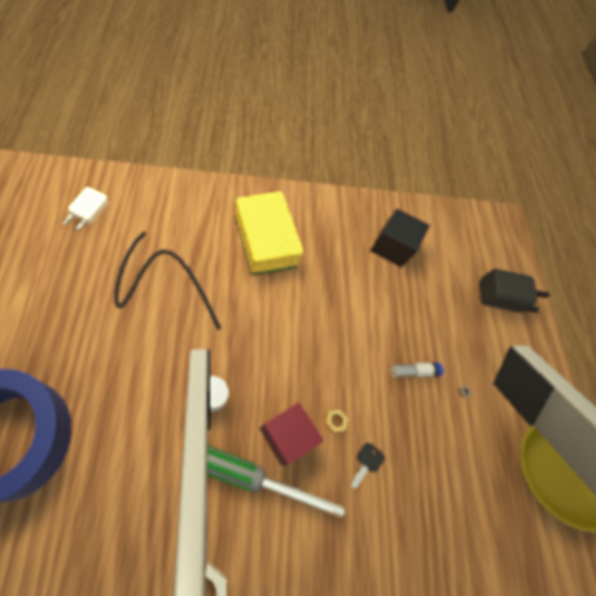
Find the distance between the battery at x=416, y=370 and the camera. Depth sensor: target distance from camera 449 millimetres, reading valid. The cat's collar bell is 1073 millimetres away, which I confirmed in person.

449 millimetres

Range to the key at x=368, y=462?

Approx. 409 millimetres

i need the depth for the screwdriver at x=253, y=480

Approx. 358 millimetres

